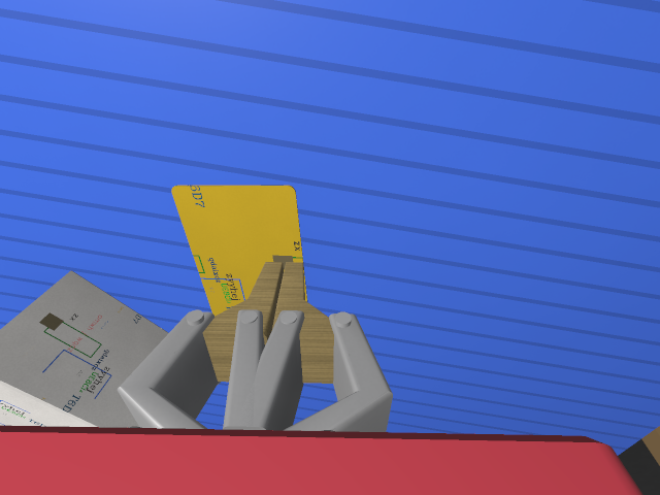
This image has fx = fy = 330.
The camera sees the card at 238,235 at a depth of 15 centimetres.
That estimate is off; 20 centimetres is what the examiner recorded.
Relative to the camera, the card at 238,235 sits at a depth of 20 centimetres.
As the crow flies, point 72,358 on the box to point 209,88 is 18 centimetres.
